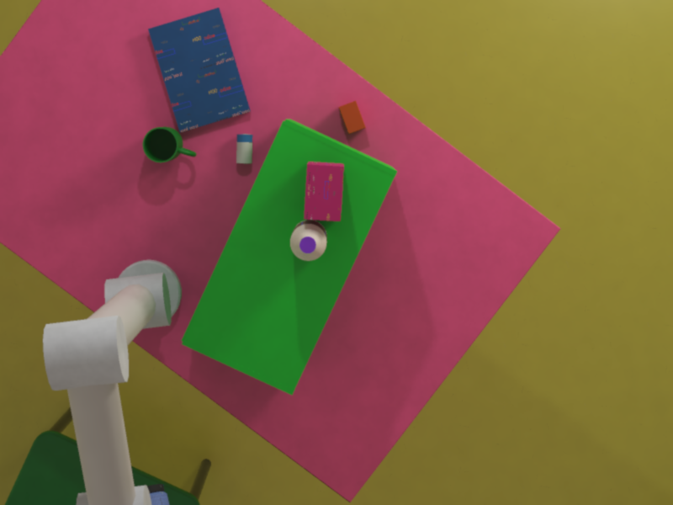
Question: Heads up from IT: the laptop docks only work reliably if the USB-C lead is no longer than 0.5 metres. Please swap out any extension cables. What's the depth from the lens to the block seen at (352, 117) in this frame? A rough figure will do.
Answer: approx. 3.3 metres

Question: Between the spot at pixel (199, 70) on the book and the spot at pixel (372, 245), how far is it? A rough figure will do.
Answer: approx. 0.5 metres

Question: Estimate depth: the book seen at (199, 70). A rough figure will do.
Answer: approx. 3.3 metres

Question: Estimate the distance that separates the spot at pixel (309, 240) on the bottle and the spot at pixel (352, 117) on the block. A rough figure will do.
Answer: approx. 0.5 metres

